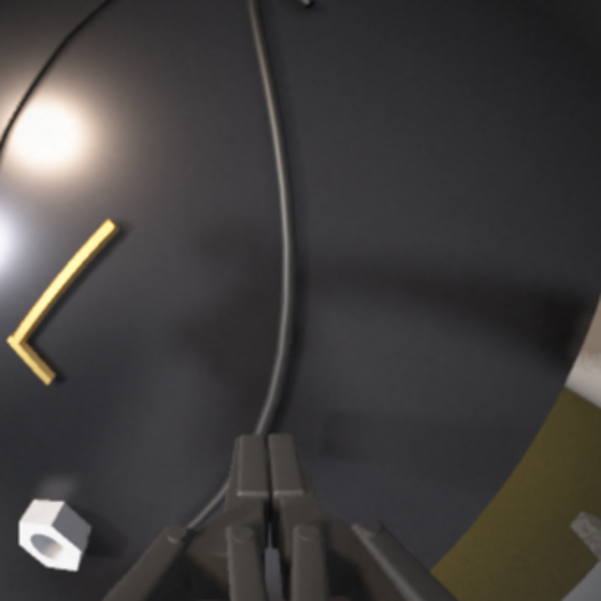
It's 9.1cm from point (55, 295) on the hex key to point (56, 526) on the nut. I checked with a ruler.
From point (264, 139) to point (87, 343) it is 8.3cm.
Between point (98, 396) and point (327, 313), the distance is 8cm.
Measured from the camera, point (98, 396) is 9.4cm away.
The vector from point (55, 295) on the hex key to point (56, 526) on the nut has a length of 9.1cm.
